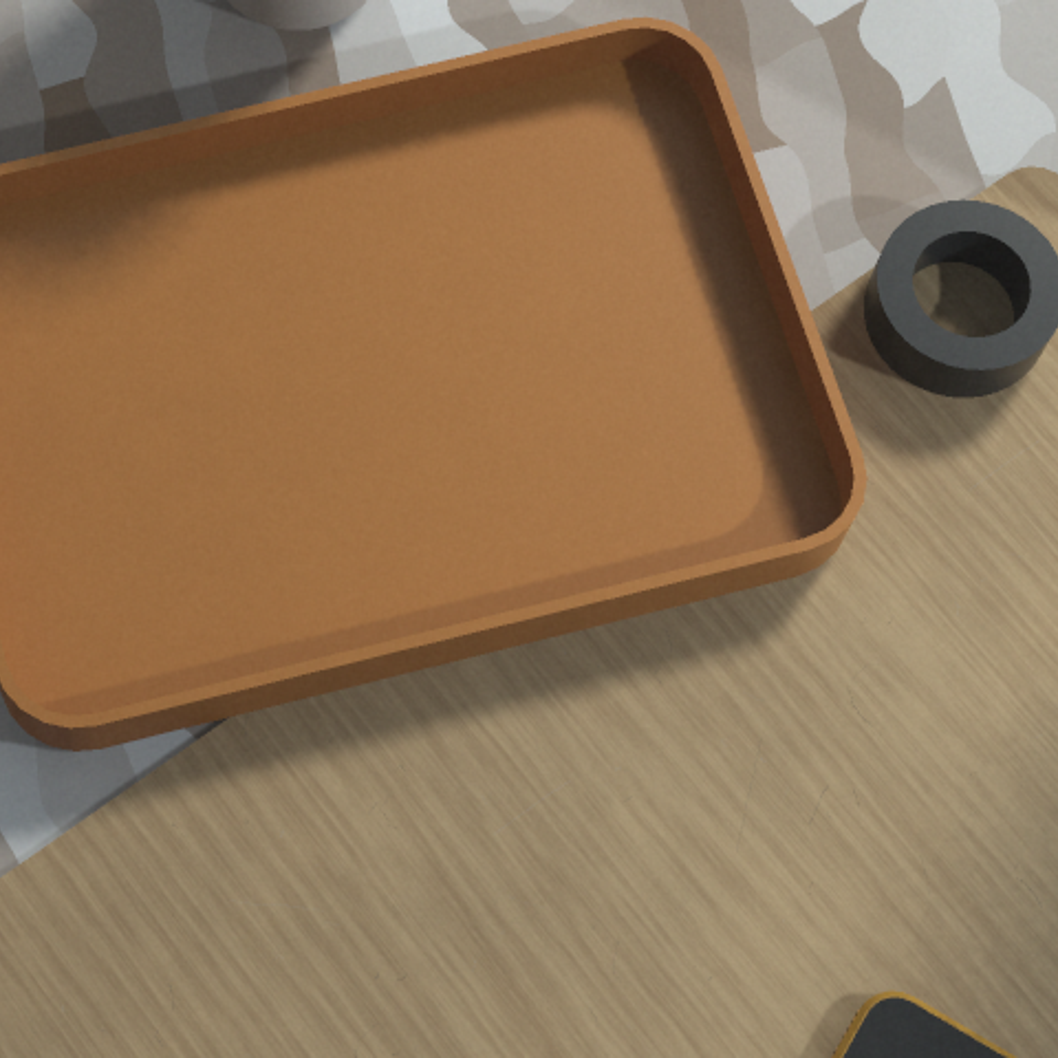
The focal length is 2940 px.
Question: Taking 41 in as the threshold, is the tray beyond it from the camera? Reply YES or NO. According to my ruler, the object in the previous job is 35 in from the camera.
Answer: NO.

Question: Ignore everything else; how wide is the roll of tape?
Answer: About 2 in.

